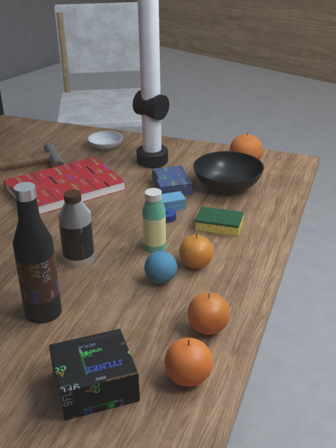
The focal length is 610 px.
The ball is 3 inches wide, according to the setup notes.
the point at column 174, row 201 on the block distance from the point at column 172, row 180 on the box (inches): 5
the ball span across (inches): 3
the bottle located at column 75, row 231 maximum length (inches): 8
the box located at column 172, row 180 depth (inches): 72
